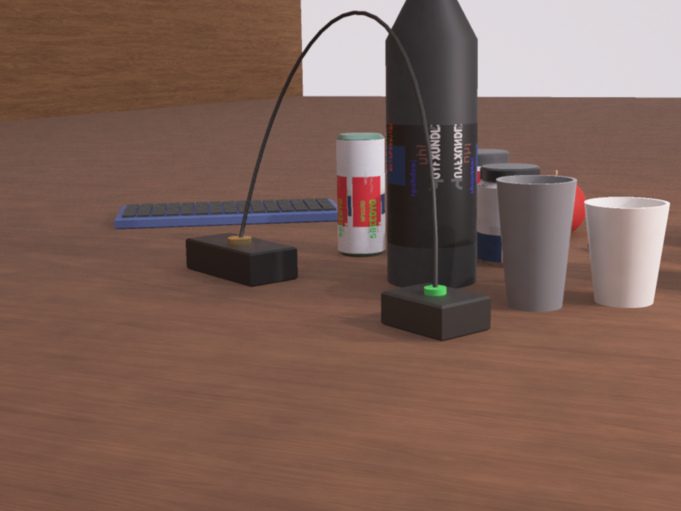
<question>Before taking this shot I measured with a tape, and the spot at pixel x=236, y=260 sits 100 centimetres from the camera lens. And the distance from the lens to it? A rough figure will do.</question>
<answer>100 centimetres</answer>
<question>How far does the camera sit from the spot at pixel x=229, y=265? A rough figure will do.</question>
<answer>101 centimetres</answer>
